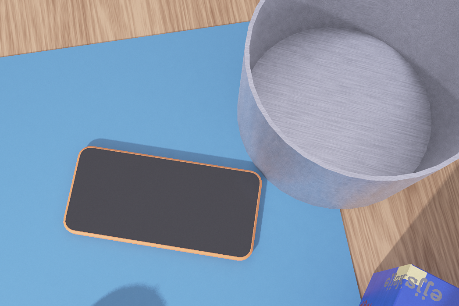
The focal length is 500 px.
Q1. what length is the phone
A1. approx. 150mm

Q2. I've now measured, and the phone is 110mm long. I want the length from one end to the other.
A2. 110mm

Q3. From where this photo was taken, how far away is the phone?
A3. approx. 291mm

